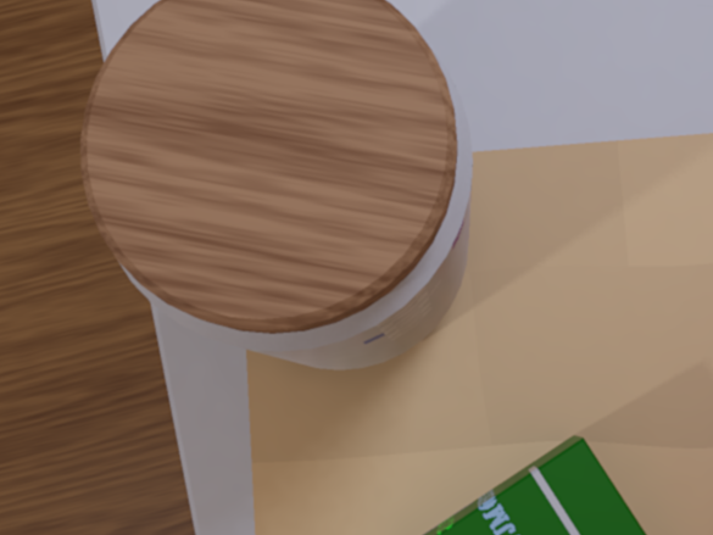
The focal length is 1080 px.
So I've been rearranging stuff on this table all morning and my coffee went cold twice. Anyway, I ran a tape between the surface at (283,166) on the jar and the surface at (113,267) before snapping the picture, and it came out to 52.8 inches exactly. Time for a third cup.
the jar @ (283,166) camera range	11.8 inches
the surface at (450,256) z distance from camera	13.2 inches
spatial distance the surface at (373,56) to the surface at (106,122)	3 inches
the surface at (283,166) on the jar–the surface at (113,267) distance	52.8 inches
